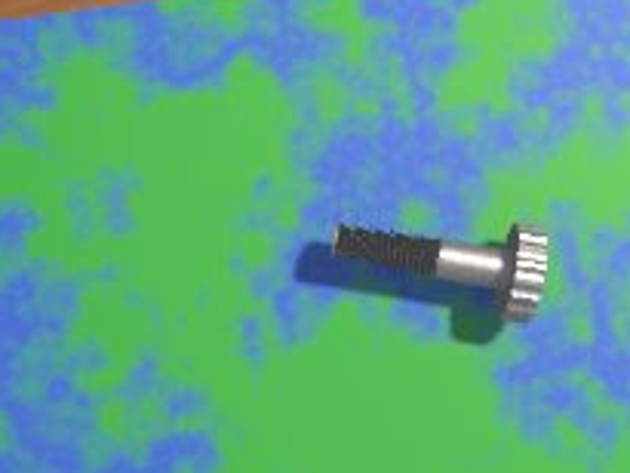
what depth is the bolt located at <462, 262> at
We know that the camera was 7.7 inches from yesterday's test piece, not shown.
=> 9.6 inches
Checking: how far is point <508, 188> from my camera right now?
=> 10.4 inches
